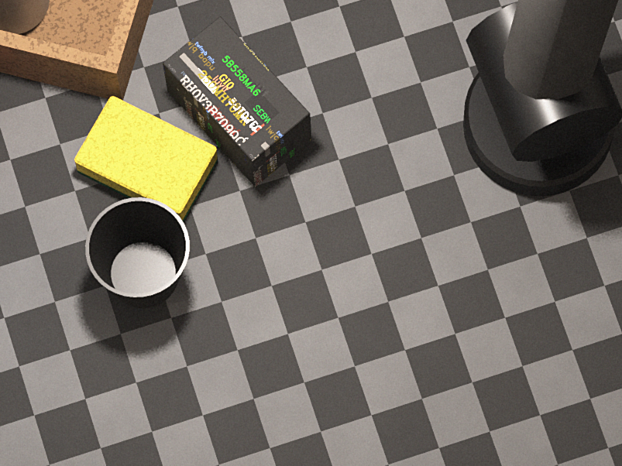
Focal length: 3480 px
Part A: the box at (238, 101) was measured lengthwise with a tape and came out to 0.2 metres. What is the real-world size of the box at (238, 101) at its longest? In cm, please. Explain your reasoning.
Real size ≈ 20.0 cm (given)
So the length is 20.0 cm.
